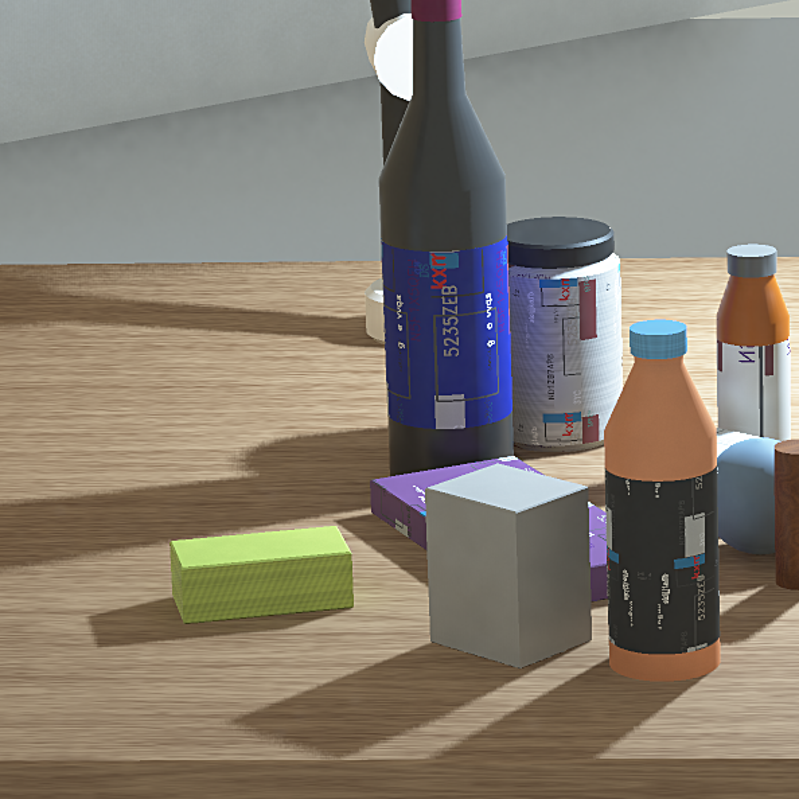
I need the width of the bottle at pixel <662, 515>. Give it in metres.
around 0.06 m
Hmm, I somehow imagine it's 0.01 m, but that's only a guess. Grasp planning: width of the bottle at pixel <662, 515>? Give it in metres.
around 0.06 m
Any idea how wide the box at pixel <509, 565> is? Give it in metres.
around 0.09 m
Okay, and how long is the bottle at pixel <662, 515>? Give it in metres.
around 0.19 m
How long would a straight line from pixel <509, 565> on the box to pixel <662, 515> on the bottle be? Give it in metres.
around 0.09 m
